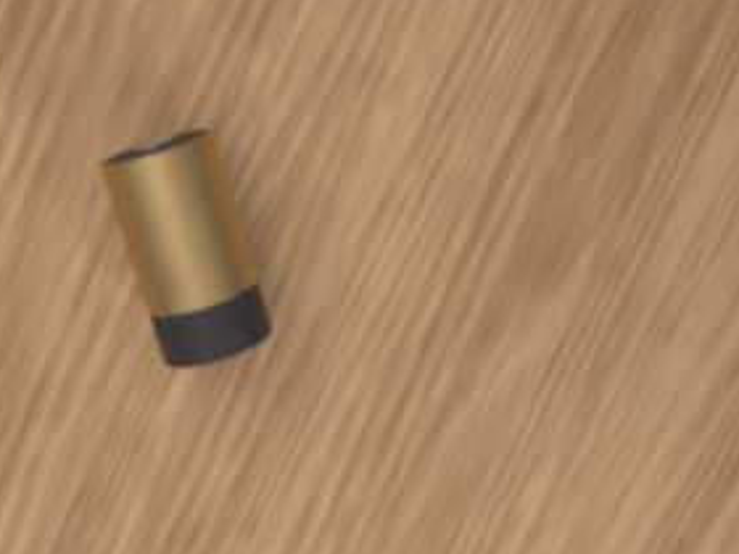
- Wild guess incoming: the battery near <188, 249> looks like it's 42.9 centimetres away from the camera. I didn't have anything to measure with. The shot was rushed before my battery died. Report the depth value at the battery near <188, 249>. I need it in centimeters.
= 36
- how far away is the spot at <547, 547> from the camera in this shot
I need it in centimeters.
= 42.9
